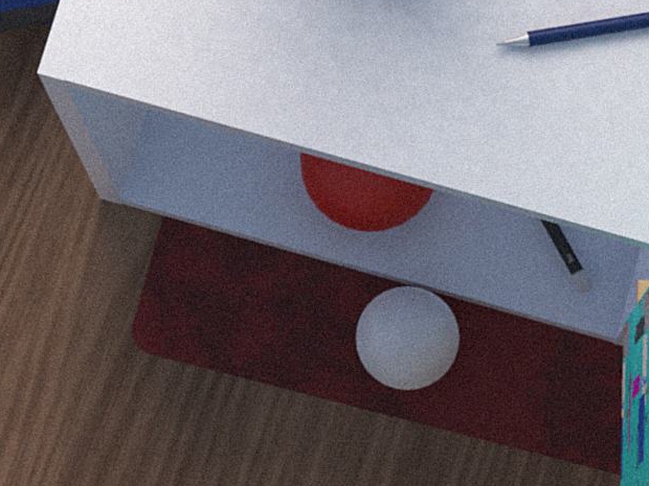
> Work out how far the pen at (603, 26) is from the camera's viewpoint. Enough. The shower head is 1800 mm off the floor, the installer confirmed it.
1142 mm
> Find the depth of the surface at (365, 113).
1144 mm
